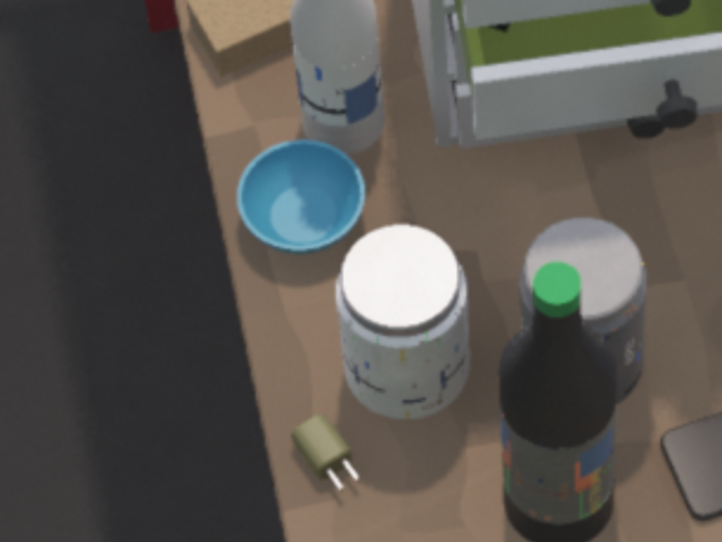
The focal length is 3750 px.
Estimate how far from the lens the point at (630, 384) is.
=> about 258 cm
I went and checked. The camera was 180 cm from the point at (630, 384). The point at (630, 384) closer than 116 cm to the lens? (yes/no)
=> no
